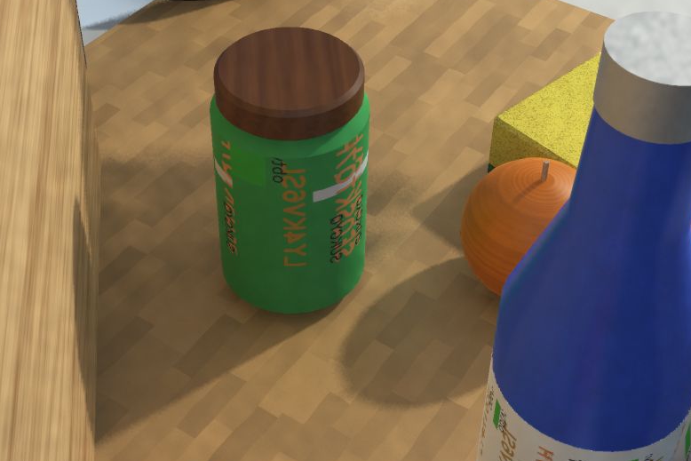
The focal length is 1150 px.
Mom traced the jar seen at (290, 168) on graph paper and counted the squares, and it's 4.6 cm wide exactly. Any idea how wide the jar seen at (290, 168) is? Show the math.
Physical size = 4.6 cm (your figure)
No estimate is needed, so the answer is 4.6 cm.
